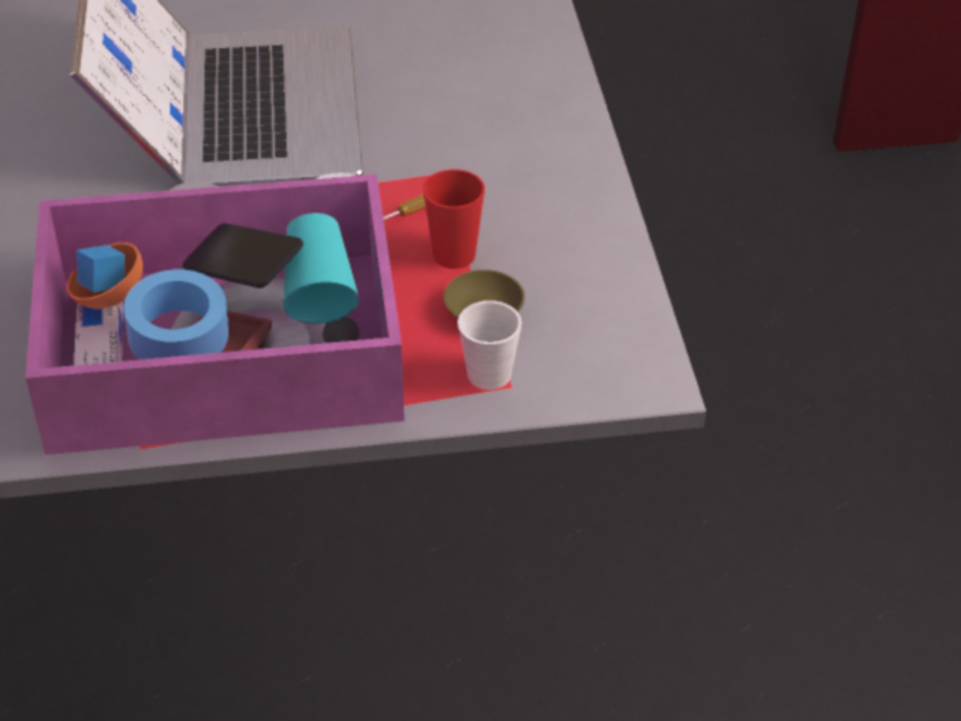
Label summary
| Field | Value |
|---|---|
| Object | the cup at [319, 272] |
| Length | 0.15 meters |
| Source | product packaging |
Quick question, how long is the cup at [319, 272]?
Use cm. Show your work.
Actual span ≈ 15.0 cm (from the question)
So the length is 15.0 cm.
